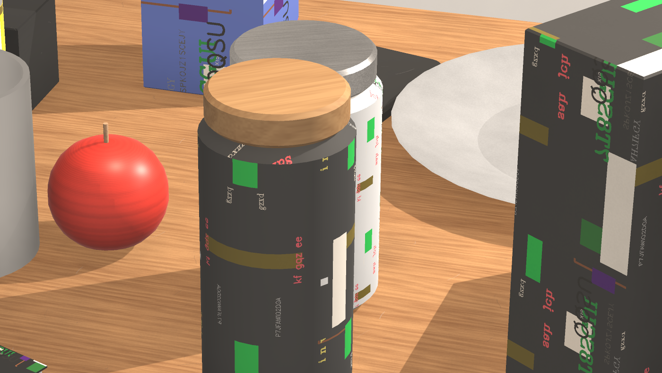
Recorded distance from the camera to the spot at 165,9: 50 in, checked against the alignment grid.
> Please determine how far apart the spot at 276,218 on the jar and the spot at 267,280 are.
1.2 in
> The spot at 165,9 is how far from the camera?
50 in
